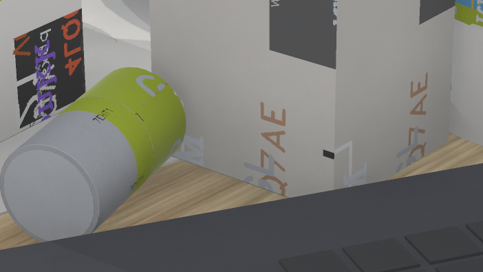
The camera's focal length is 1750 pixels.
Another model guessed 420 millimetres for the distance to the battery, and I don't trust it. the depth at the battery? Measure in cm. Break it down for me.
Physical size ~ 3.2 cm
Edges: (59, 113), (128, 197)
Apparent size = sqrt((128 - 59)**2 + (197 - 113)**2) = 109 px
Distance from the camera = focal length * physical size / apparent size = 1750 * 3.2 / 109 = 51.4 cm
